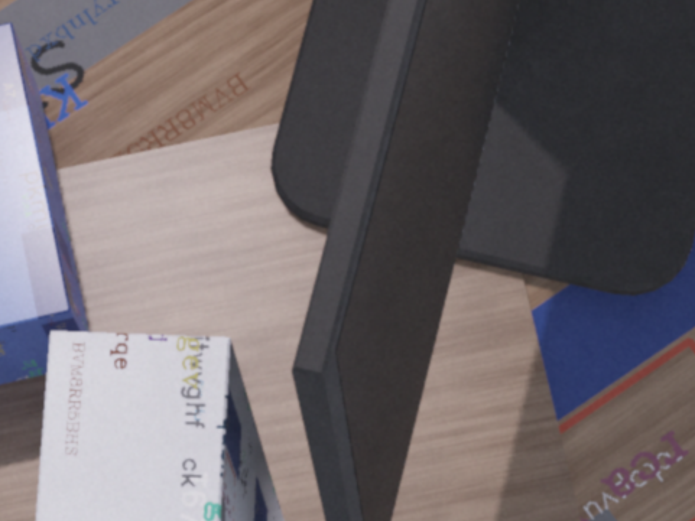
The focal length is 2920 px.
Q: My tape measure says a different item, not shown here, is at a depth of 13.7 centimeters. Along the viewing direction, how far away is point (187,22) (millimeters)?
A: 1200
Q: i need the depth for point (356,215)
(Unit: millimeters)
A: 702
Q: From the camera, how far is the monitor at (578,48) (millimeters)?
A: 1177
